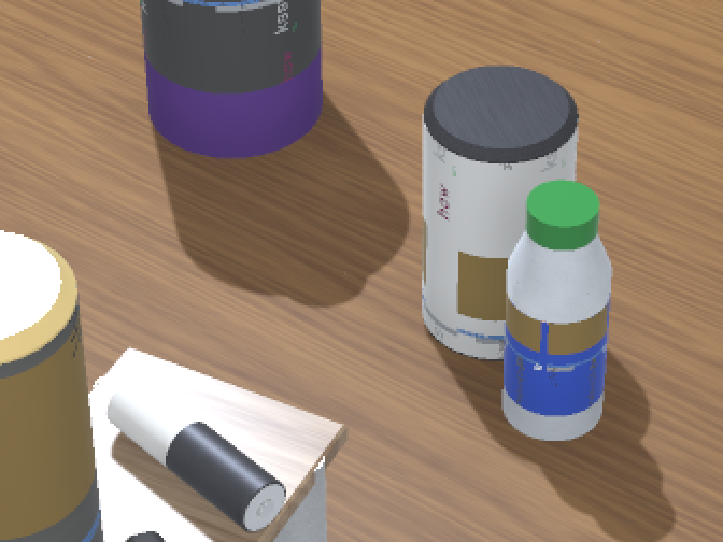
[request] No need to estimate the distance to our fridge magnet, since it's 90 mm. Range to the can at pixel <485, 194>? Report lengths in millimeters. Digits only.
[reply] 1103
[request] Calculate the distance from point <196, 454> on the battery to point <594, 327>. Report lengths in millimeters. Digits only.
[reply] 330
